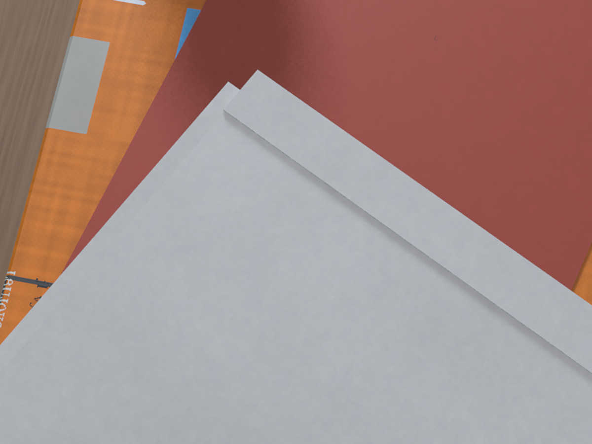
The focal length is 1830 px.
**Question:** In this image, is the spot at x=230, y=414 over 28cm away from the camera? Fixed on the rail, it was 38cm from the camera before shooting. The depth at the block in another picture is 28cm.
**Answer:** yes

